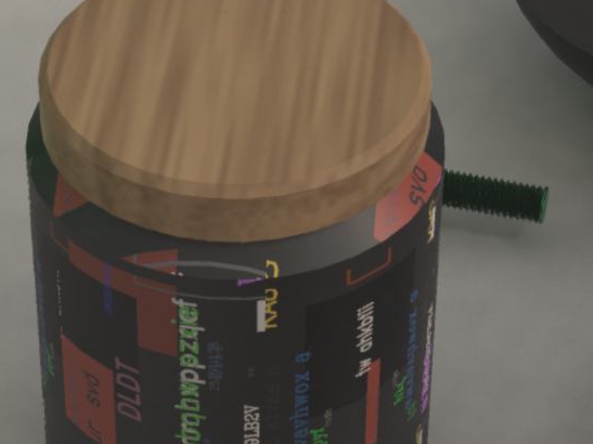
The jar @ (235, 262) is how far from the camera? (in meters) 0.527 meters
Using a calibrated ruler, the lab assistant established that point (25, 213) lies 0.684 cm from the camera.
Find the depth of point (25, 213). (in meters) 0.684 cm can't be right. It looks like about 0.684 meters.
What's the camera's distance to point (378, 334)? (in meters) 0.553 meters
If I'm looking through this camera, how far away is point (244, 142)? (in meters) 0.528 meters
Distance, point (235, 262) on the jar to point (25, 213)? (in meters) 0.168 meters
